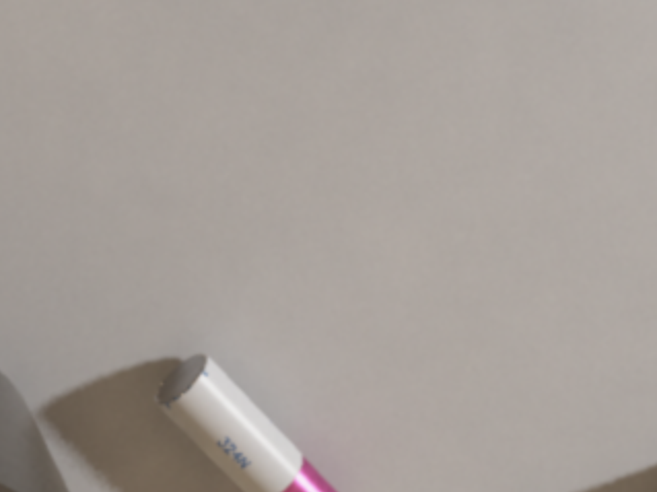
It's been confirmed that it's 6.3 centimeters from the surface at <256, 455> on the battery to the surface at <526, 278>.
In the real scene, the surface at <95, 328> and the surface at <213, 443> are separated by 3 centimeters, point to point.
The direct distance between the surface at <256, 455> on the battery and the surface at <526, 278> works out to 6.3 centimeters.
